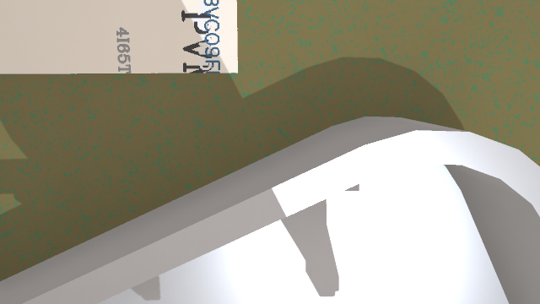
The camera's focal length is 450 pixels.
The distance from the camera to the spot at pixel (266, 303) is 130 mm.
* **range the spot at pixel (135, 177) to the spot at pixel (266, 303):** 52 mm
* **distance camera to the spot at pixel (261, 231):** 127 mm
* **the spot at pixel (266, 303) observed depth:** 130 mm
